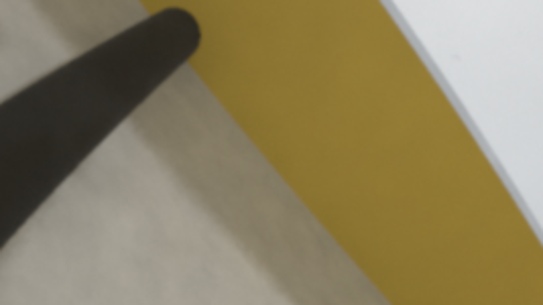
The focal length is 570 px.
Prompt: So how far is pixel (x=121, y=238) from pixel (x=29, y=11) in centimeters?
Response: 28.5 cm.

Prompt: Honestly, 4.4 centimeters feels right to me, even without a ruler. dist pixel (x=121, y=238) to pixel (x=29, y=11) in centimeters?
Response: 28.5 cm.

